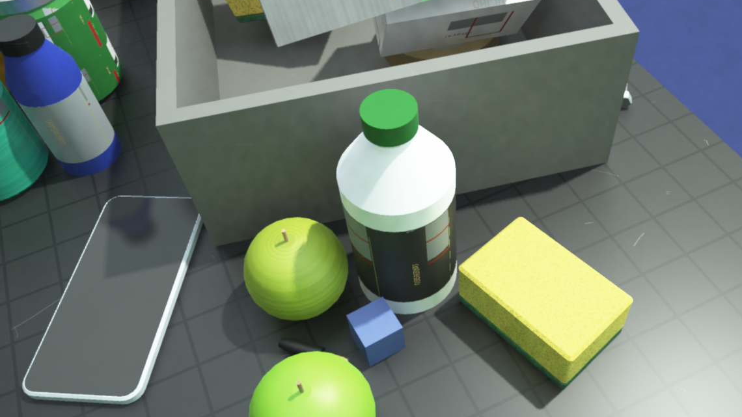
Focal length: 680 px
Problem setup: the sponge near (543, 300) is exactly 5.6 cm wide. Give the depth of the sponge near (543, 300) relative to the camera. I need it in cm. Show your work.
Real size = 5.6 cm (your figure)
Edges: (505, 339), (576, 257)
Size in pixels = √((576 − 505)² + (339 − 257)²) = 108 px
Distance from the camera = focal length × real size ÷ size in pixels = 680 × 5.6 ÷ 108 = 35.3 cm
